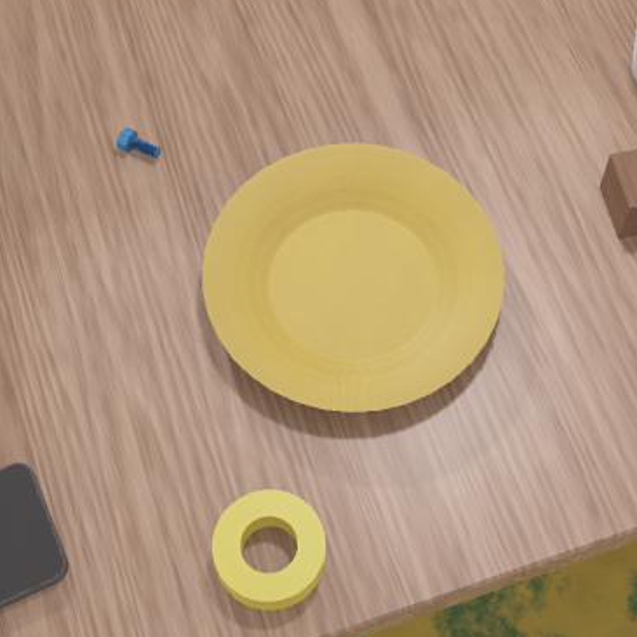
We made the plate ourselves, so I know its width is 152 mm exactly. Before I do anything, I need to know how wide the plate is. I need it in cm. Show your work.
True size = 15.2 cm, as given
No estimate is needed, so the answer is 15.2 cm.
